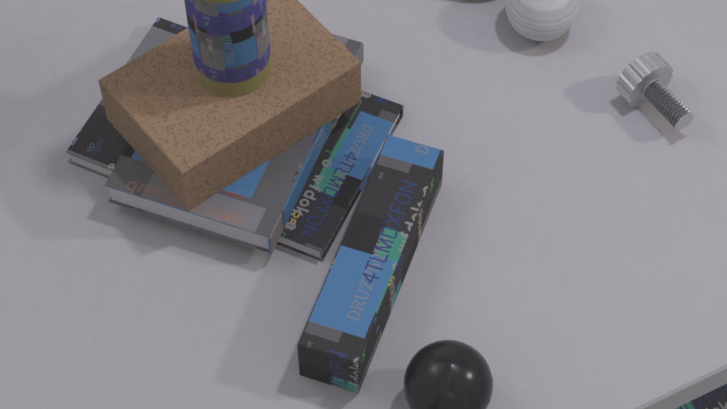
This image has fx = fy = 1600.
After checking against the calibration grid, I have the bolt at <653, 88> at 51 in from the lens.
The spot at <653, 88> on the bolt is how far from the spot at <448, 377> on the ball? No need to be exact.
13 in
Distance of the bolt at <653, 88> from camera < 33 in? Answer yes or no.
no
